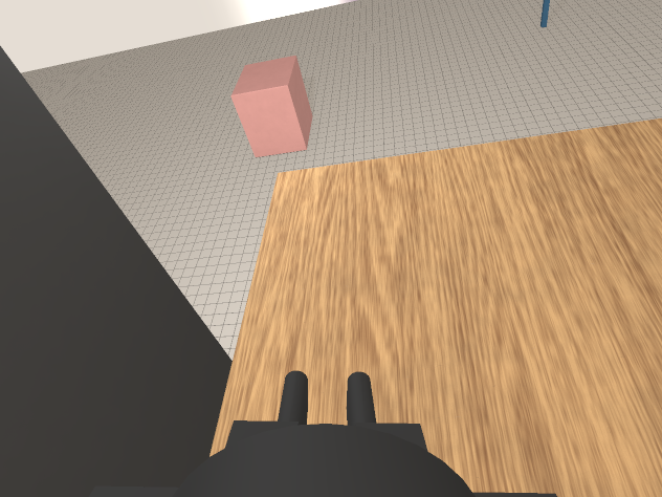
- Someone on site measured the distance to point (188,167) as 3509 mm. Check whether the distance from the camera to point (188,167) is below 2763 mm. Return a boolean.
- false
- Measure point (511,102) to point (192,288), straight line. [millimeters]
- 2555 mm
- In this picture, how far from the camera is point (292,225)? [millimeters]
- 835 mm.
